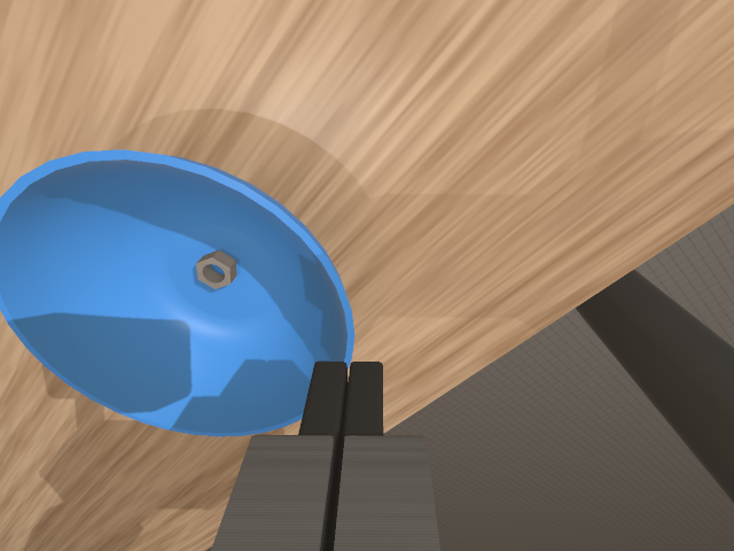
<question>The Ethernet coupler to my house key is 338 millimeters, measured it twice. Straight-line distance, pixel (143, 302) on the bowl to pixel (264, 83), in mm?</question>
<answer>128 millimeters</answer>
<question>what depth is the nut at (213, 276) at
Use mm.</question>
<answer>179 millimeters</answer>
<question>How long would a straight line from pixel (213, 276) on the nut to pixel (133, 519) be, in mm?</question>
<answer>307 millimeters</answer>
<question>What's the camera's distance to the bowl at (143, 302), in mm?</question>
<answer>186 millimeters</answer>
